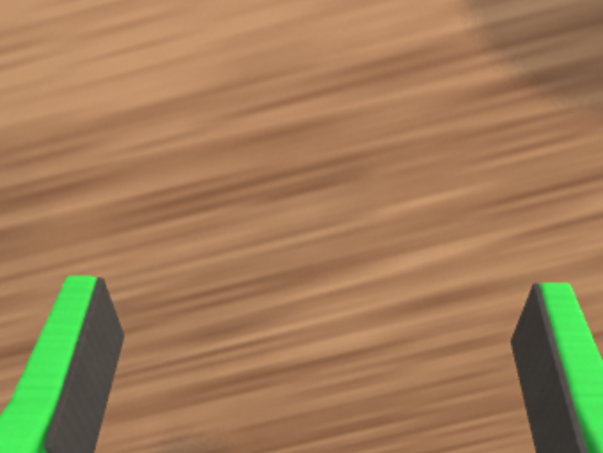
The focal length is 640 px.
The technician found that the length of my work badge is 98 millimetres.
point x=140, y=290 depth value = 189 millimetres
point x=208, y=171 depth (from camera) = 175 millimetres
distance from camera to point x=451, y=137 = 172 millimetres
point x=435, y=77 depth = 166 millimetres
